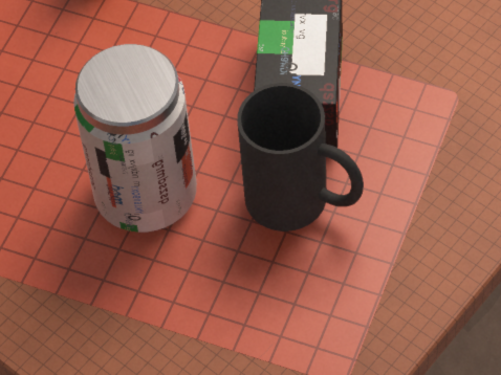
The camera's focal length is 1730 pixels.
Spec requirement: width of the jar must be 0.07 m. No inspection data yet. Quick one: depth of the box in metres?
1.43 m
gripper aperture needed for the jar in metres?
0.08 m
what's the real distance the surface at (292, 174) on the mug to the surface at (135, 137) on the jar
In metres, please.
0.13 m
